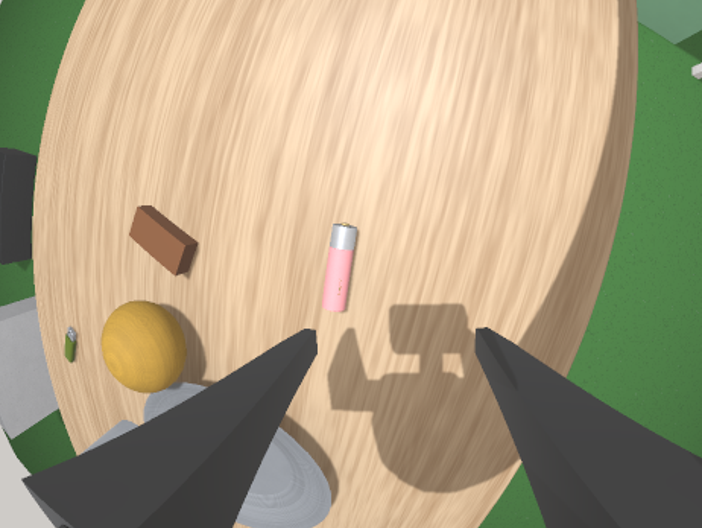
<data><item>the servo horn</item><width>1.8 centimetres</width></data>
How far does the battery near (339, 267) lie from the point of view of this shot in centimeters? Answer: I'd estimate 18.4 centimetres.
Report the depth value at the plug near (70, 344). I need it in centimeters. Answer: Looks like 26.3 centimetres.
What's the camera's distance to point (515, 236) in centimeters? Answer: Roughly 17.6 centimetres from the viewpoint.
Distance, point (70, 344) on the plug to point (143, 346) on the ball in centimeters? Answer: approx 20.5 centimetres
